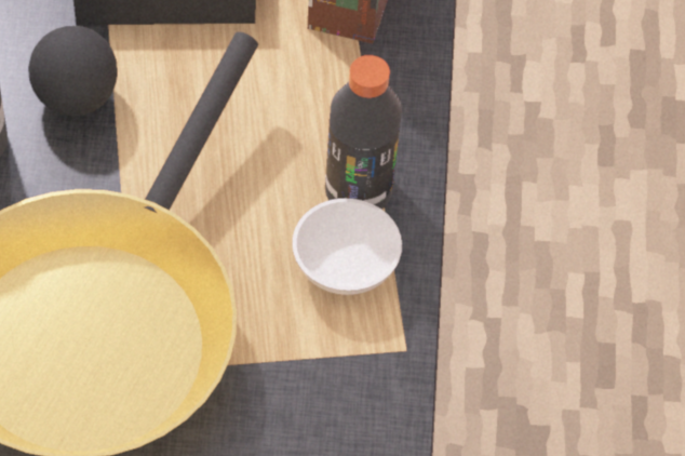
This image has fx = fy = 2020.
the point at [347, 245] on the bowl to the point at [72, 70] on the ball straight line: 26 cm
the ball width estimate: 7 cm
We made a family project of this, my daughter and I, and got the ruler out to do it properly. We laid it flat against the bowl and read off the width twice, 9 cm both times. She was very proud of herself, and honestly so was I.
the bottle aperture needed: 6 cm
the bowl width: 9 cm
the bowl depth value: 170 cm
